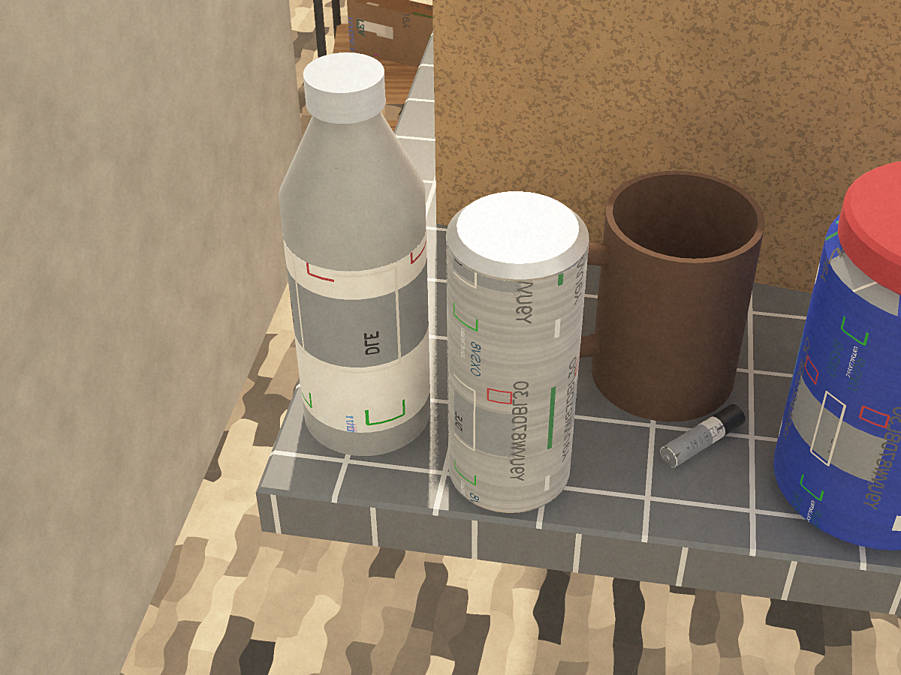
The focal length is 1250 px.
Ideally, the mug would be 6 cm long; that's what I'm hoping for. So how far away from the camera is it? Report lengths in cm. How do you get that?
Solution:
Physical size ≈ 11.4 cm
Opposite edges: (640, 417), (689, 171)
Apparent size = √((689 - 640)² + (417 - 171)²) = 251 px
Distance from the camera = focal length × physical size / apparent size = 1250 × 11.4 / 251 = 56.8 cm
